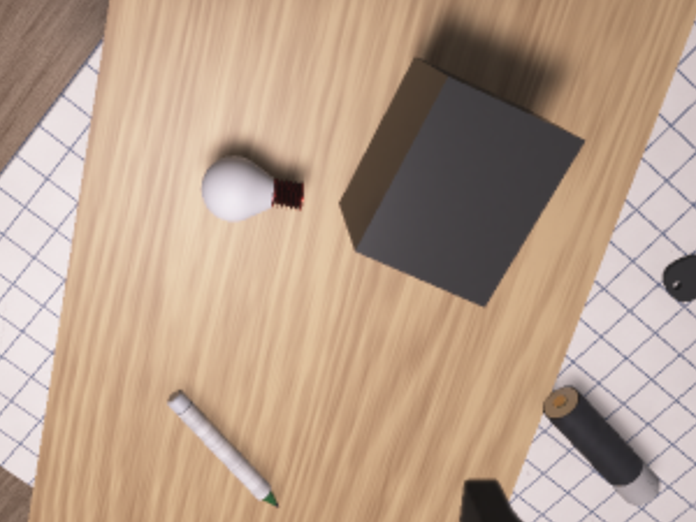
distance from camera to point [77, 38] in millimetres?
Around 1128 mm.
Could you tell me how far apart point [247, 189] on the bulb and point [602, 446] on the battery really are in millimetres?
Around 224 mm.
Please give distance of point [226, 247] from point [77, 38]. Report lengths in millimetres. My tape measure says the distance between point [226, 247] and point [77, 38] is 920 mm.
920 mm.
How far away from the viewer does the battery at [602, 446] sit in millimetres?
Around 408 mm.
